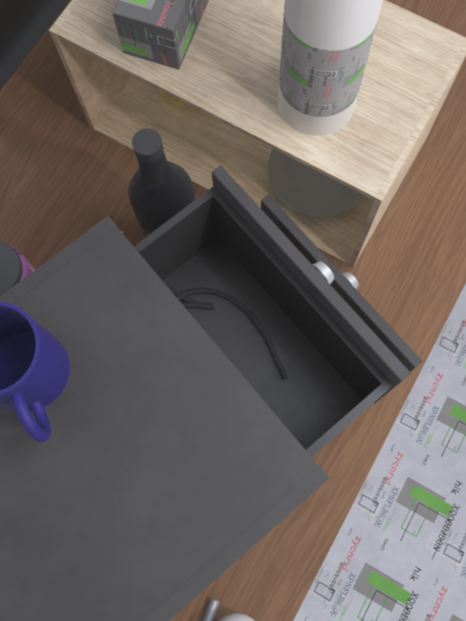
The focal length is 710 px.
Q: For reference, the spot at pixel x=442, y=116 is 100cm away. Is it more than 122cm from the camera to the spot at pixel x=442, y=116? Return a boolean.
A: false
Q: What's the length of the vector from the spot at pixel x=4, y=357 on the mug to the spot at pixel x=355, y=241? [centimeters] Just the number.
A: 51.8
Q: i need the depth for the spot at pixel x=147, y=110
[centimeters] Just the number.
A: 100.5
